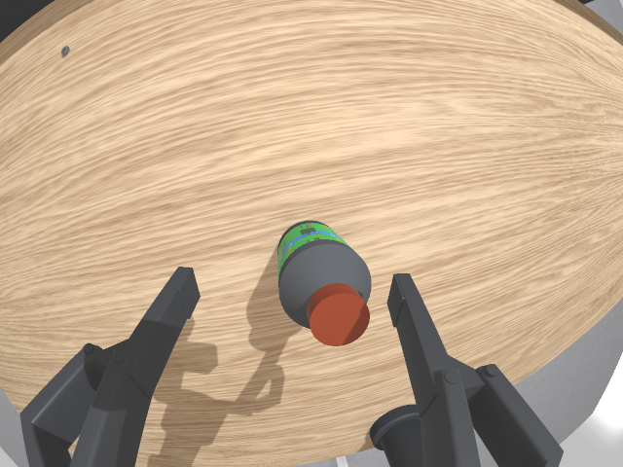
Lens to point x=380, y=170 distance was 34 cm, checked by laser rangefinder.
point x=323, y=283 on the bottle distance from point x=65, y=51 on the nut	49 cm
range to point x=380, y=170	34 cm
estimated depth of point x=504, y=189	37 cm
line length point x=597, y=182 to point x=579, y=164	11 cm
